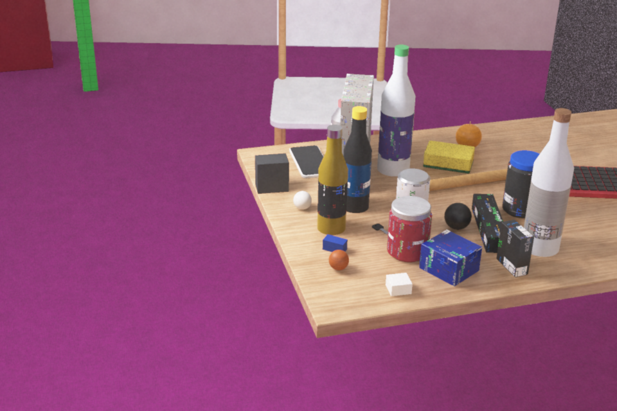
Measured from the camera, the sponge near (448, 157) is 7 ft away.
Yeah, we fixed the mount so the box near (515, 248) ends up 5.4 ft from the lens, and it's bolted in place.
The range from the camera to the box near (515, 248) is 5.4 ft.
